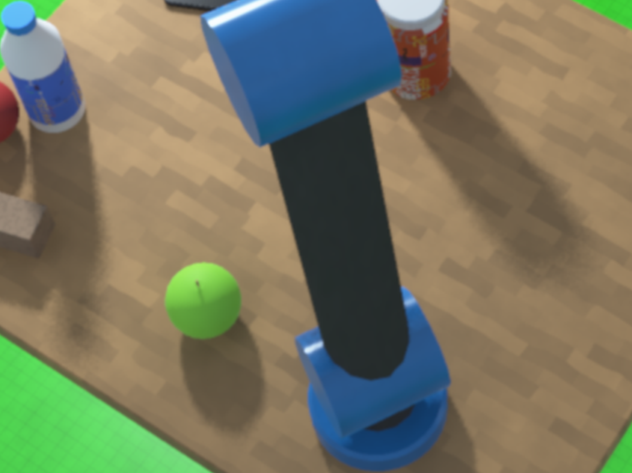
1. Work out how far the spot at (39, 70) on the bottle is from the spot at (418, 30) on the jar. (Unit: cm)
36 centimeters
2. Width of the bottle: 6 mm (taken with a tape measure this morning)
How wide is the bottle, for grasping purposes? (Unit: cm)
I think there's been a mix-up: it looks like 6 centimeters, not 6 mm.
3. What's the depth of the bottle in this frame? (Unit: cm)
166 centimeters
